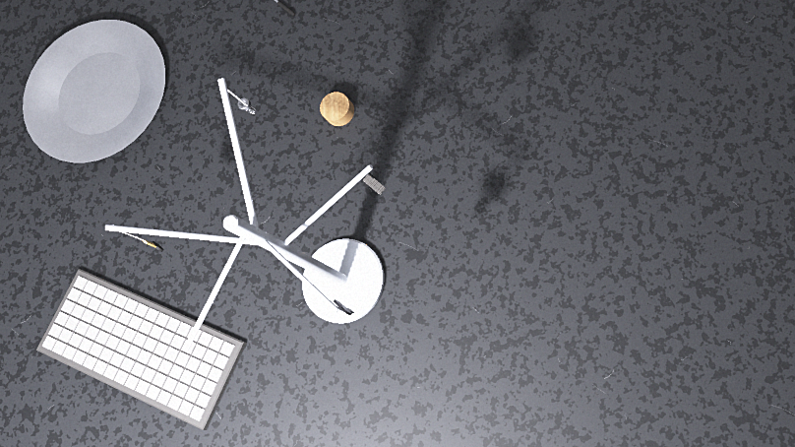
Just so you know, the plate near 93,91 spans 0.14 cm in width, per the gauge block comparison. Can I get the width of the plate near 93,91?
That 0.14 cm doesn't fit this picture. I'd estimate 25 cm.
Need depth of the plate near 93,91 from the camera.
161 cm.
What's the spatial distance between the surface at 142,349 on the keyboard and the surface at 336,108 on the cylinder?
45 cm.
